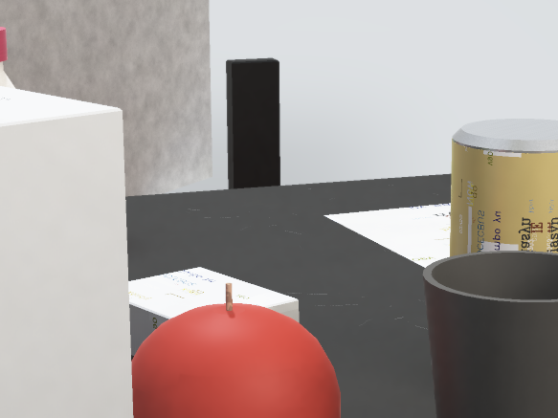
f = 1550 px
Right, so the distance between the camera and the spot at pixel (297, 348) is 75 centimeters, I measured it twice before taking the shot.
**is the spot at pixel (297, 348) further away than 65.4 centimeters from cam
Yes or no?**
Yes

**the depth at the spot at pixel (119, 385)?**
Approximately 69.2 centimeters

